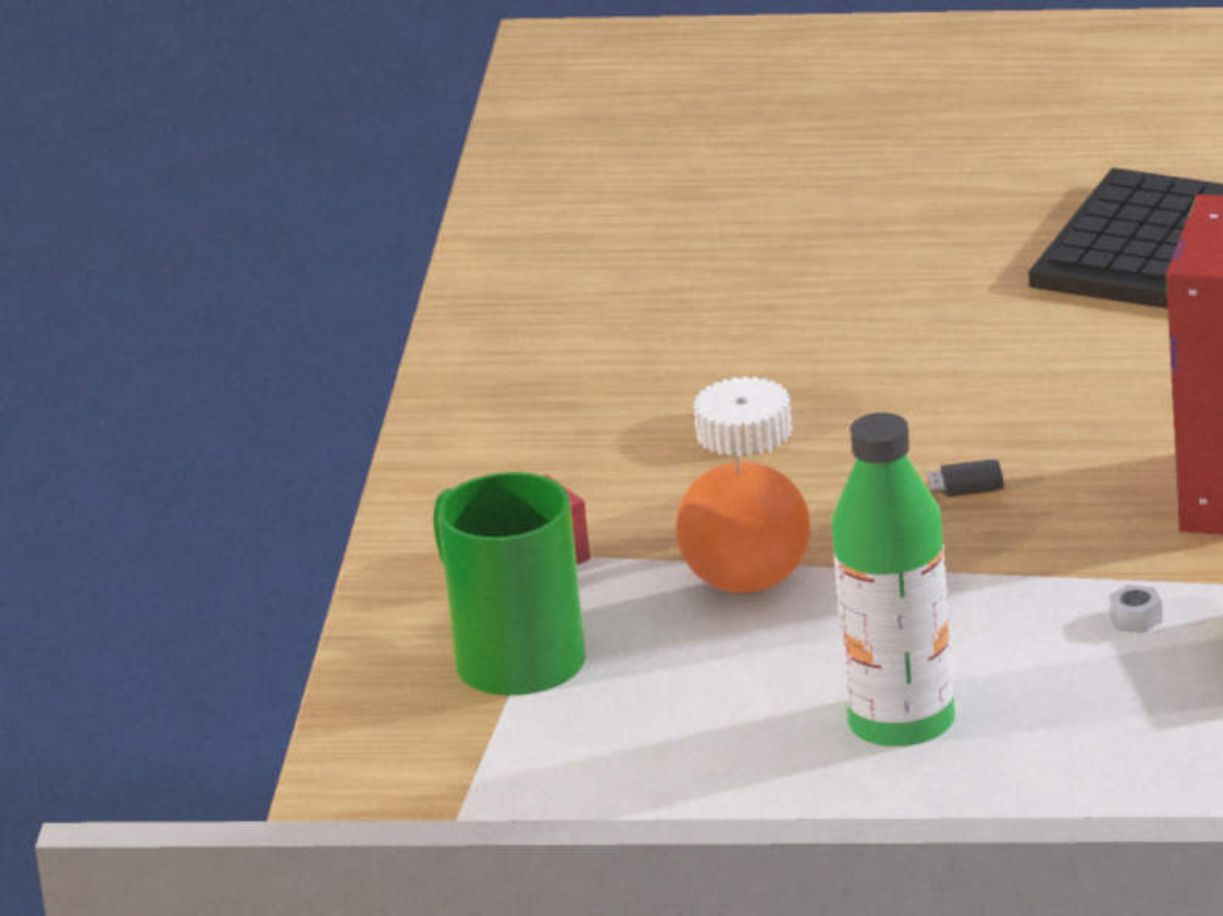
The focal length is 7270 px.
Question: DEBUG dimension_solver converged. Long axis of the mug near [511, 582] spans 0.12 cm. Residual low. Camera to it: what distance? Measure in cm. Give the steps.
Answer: 0.12 cm can't be right, so I'll go by the picture.
Real span ≈ 11.9 cm
Edges: (497, 474), (520, 694)
Span in pixels = √((520 − 497)² + (694 − 474)²) = 221 px
Distance = focal length × real span / span in pixels = 7270 × 11.9 / 221 = 391.5 cm
